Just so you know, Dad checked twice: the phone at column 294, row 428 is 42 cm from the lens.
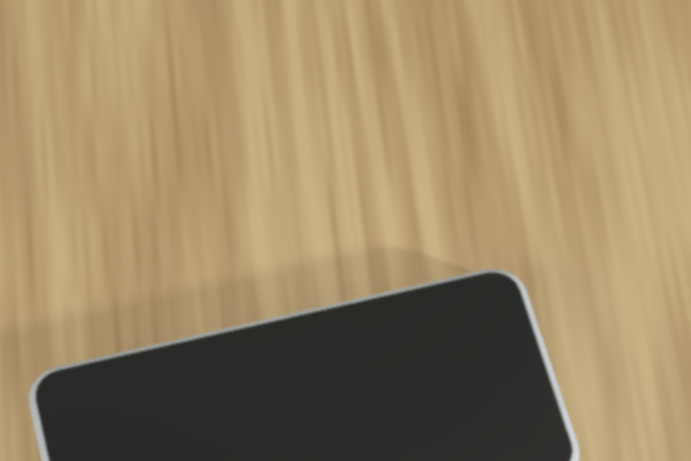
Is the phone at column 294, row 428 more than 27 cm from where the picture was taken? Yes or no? yes
